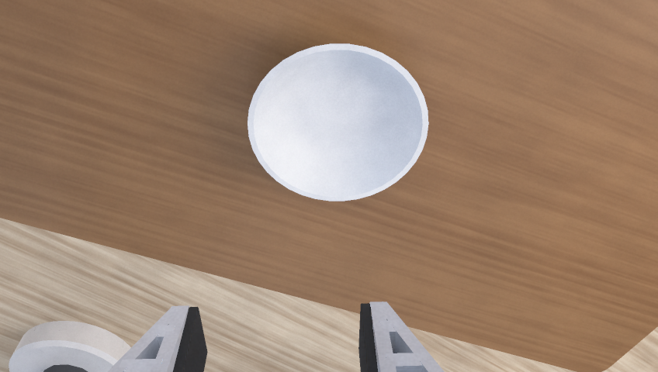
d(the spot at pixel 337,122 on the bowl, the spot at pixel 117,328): 24.2cm
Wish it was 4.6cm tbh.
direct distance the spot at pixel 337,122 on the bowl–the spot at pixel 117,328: 24.2cm
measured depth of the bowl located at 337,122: 29.1cm
